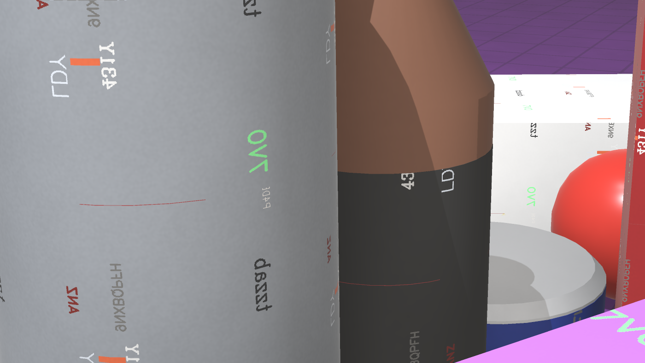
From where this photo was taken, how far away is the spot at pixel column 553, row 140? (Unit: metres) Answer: 0.449
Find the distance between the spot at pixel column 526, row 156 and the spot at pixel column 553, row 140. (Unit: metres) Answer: 0.014
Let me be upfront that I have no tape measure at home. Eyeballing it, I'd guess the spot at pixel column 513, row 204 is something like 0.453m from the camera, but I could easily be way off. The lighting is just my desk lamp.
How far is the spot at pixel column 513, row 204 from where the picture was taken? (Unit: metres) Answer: 0.459
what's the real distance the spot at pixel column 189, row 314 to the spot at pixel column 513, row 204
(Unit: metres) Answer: 0.29
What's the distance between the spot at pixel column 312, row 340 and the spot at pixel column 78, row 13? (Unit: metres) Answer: 0.082
